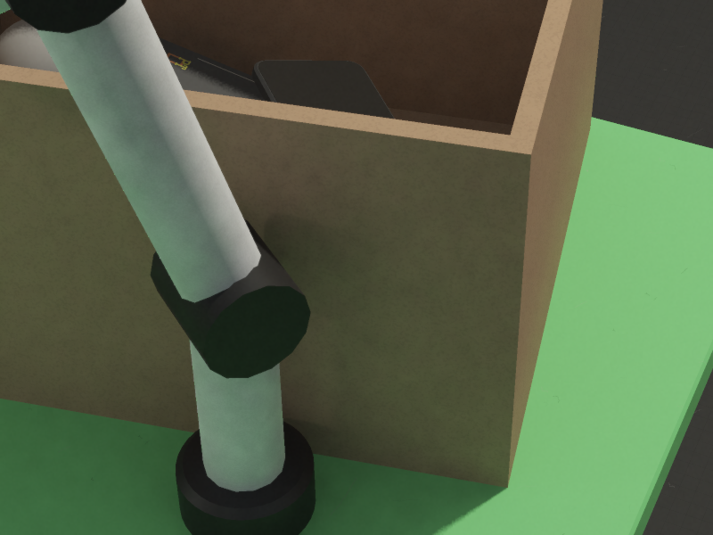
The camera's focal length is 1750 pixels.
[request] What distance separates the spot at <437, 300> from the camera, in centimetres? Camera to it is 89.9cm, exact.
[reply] 89.9cm
